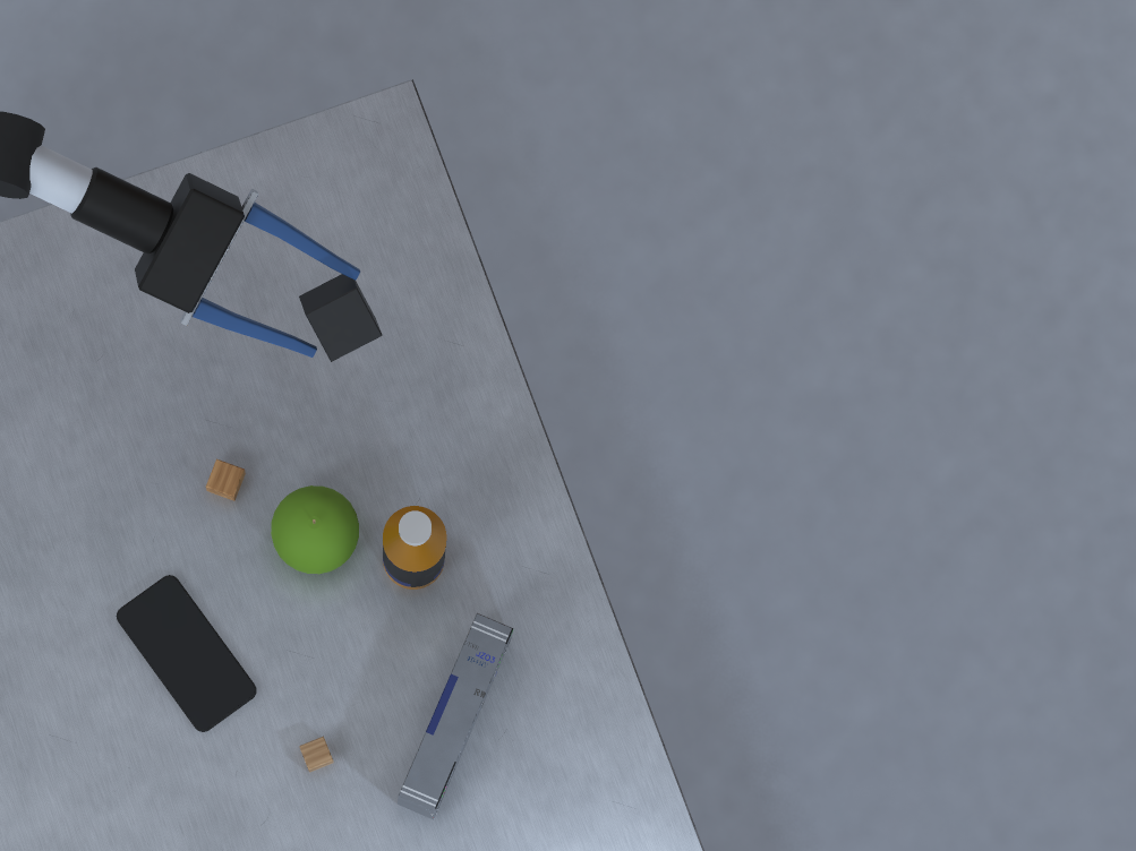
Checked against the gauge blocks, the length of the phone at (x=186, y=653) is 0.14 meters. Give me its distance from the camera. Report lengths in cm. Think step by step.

Actual span ≈ 14.0 cm, as given
Endpoints: (142, 592), (230, 714)
Apparent span = √((230 - 142)² + (714 - 592)²) = 150 px
Focal length ≈ 3330 px
Depth = focal length · actual span / apparent span = 3330 · 14.0 / 150 = 310.8 cm
